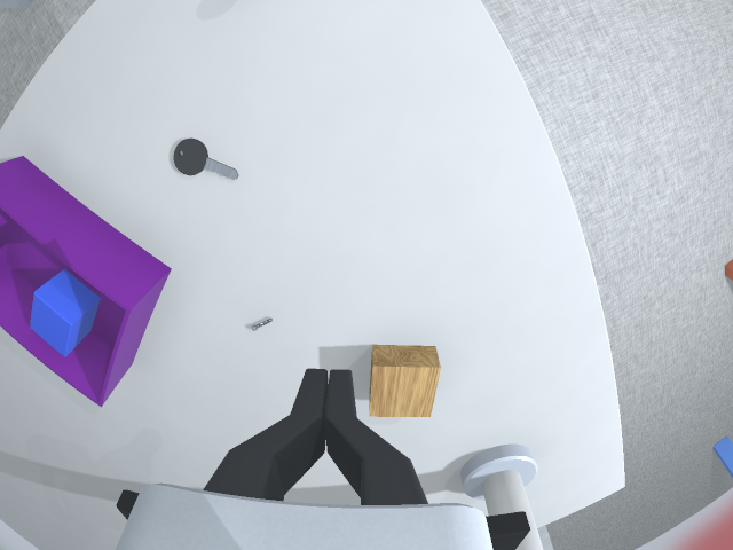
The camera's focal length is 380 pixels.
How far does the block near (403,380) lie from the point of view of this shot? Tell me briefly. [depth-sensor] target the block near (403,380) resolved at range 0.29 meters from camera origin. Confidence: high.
0.29 meters.
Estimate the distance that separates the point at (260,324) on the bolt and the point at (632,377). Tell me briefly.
It comes to 1.679 meters.
